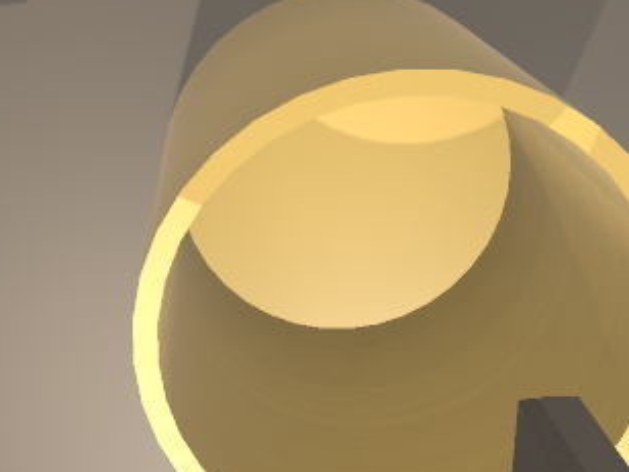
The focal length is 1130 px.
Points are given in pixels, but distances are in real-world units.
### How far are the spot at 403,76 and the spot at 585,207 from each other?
roughly 0.049 m

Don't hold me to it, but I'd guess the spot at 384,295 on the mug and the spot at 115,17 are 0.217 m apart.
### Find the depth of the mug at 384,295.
roughly 0.217 m

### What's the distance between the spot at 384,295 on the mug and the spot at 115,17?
roughly 0.072 m

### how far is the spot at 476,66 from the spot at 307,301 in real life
roughly 0.091 m

